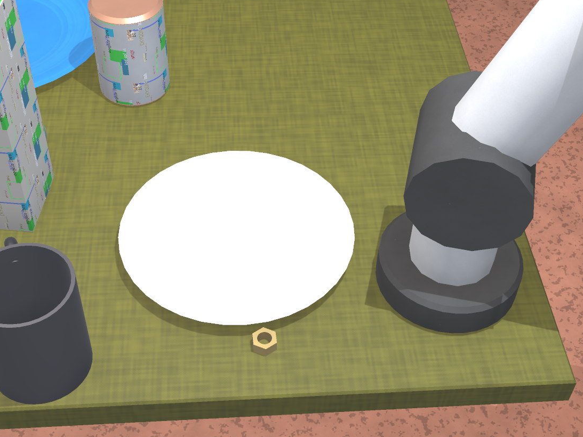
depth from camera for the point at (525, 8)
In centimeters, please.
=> 219.8 cm
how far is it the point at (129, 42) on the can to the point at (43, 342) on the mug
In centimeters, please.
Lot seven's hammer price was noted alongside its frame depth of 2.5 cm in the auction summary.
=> 35.5 cm
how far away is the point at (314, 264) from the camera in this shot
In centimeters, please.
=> 80.7 cm
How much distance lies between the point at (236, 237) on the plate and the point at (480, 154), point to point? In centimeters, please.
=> 27.2 cm
